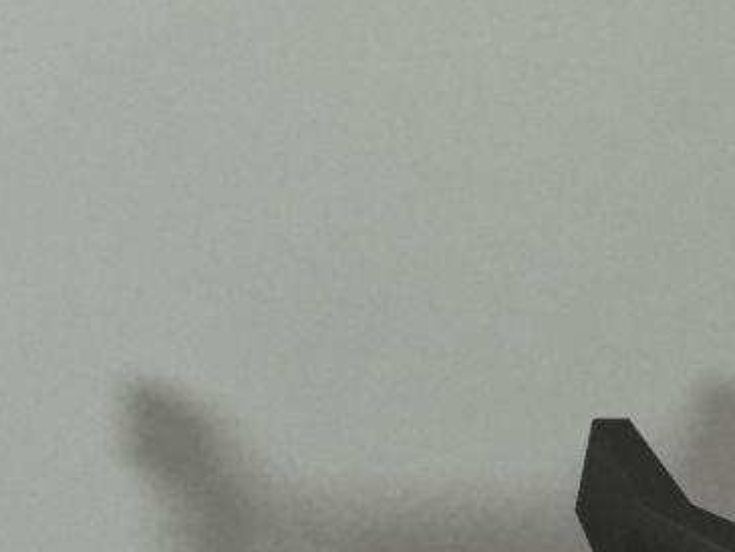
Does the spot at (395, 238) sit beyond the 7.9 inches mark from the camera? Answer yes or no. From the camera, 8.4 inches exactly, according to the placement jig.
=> yes
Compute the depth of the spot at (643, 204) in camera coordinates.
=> It's 8.4 inches away.
